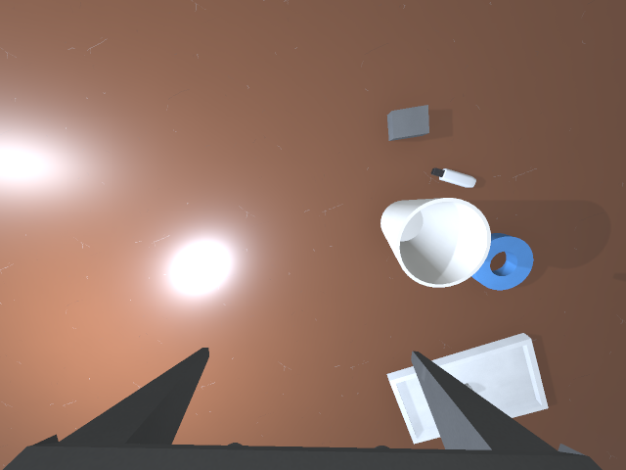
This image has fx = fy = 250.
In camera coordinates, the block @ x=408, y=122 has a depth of 10.8 inches.
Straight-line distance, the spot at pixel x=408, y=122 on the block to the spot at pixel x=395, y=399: 15.1 inches.
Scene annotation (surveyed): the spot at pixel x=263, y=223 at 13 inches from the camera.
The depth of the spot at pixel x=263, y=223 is 13 inches.
